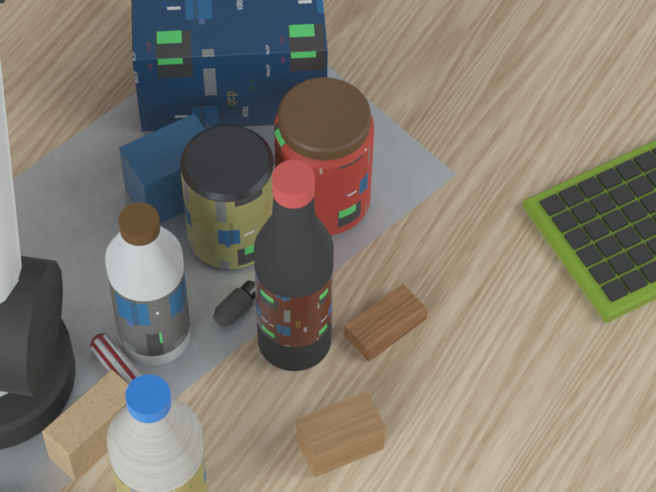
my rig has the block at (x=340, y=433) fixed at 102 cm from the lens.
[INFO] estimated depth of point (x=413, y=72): 119 cm
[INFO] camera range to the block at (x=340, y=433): 102 cm
